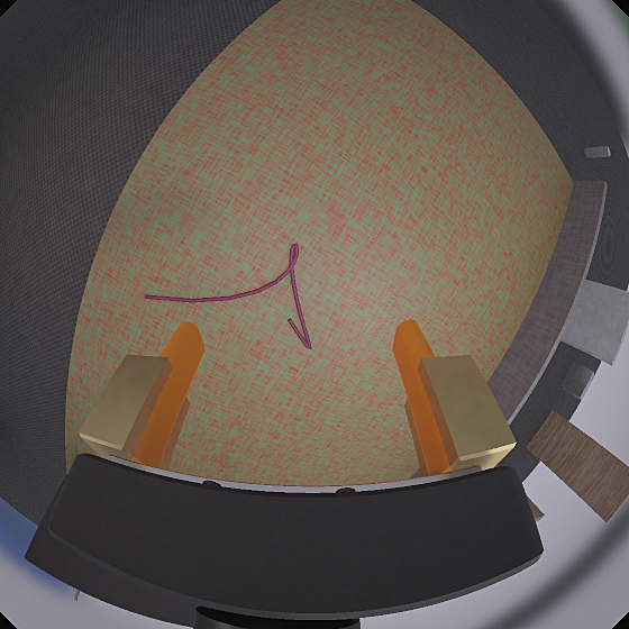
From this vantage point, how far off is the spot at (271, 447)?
44.9 cm.
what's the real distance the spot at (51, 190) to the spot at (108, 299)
131.8 cm.
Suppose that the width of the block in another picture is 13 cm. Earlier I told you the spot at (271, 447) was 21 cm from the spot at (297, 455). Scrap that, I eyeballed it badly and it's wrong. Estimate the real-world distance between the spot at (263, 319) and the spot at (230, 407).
16.2 cm.
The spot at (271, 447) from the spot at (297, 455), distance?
5.5 cm.
